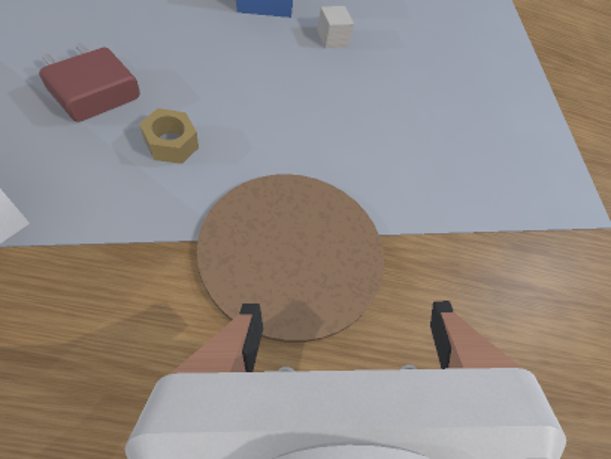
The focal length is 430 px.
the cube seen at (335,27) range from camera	0.316 m.
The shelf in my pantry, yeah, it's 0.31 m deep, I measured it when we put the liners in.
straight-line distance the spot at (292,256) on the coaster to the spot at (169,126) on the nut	0.105 m.
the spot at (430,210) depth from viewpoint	0.269 m.
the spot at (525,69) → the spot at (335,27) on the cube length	0.167 m.
